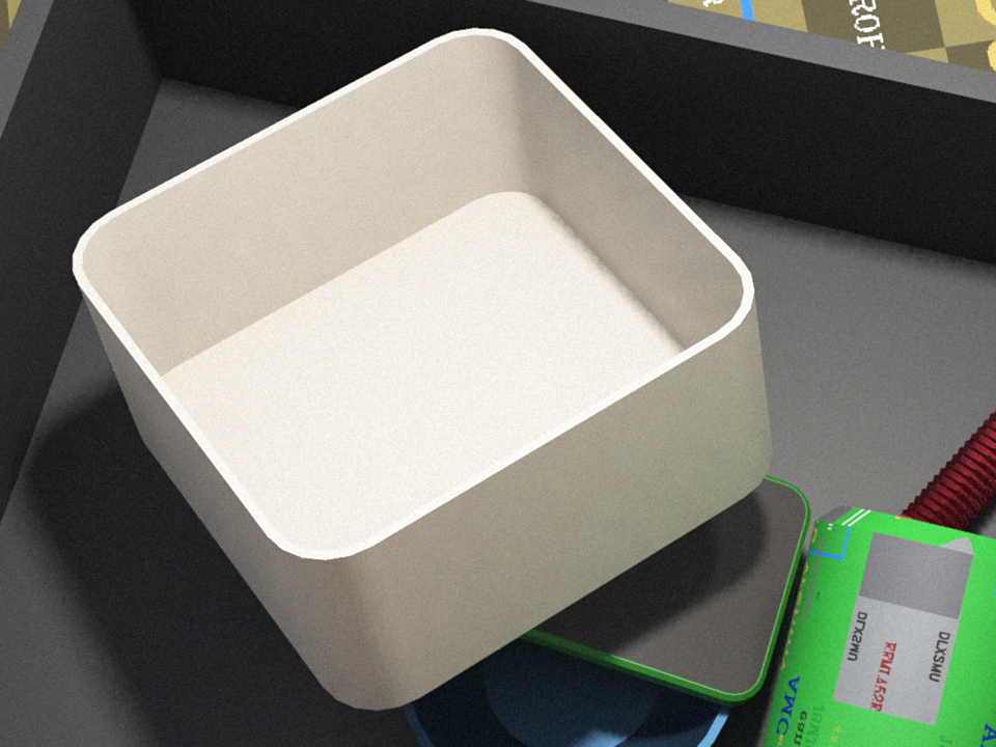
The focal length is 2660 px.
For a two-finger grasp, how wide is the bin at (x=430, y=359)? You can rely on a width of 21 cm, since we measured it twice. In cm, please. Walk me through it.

Physical size: about 21.0 cm (from the question)
Answer: 21.0 cm
